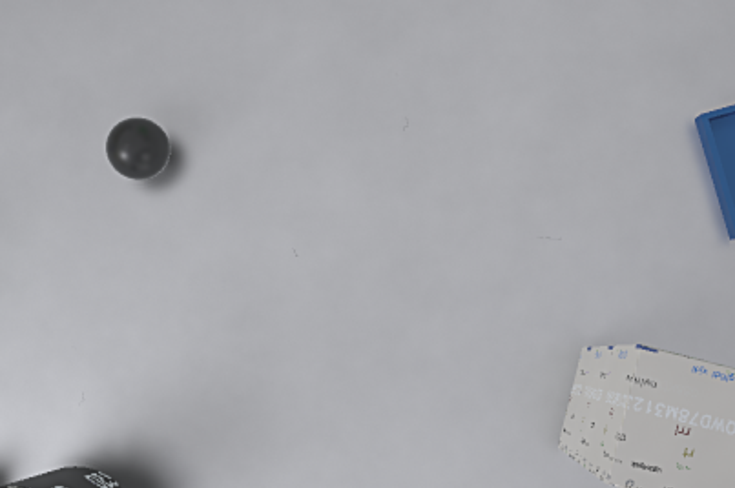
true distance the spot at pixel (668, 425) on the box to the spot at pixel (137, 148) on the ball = 39.6 centimeters
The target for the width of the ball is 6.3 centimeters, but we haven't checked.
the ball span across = 4 centimeters
